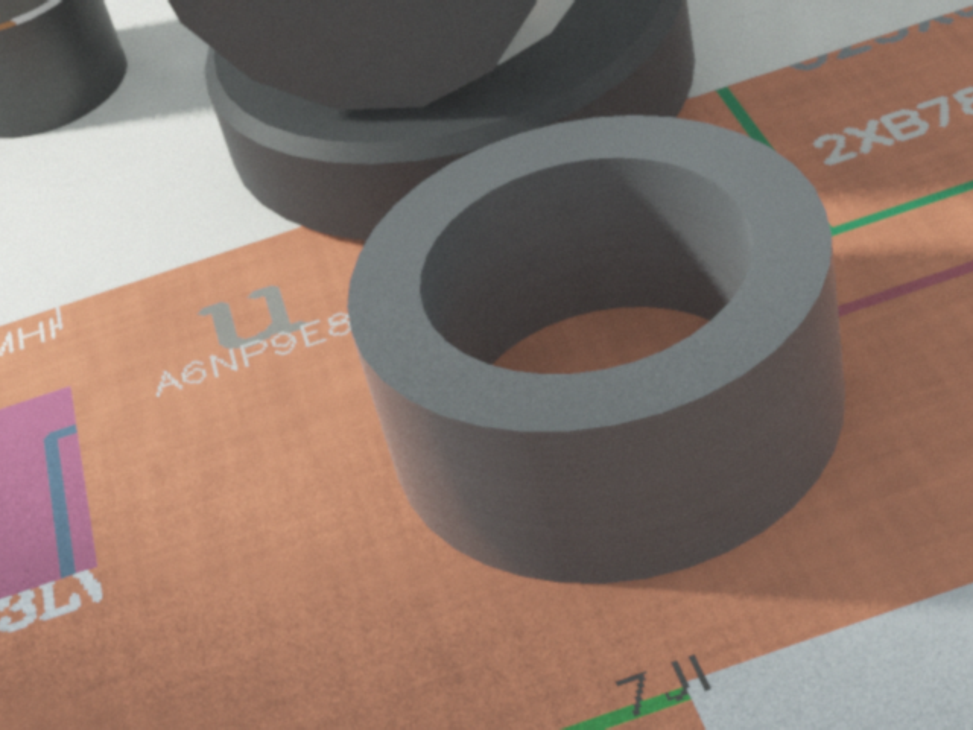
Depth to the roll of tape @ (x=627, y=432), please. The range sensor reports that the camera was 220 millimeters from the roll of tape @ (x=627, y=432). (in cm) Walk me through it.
Distance from the camera = 22.0 cm (from the question)
No estimate is needed, so the answer is 22.0 cm.
